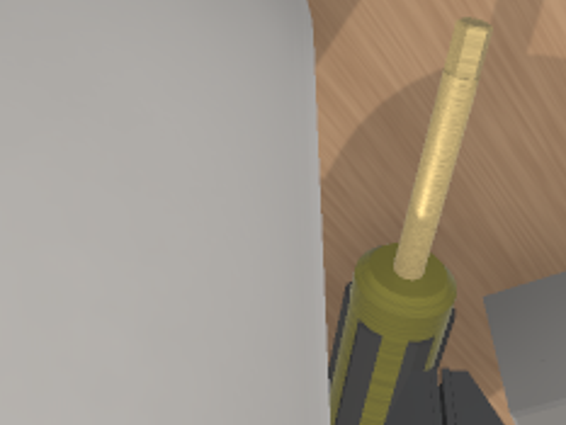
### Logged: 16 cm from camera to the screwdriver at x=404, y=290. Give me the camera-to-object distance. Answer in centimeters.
16 cm

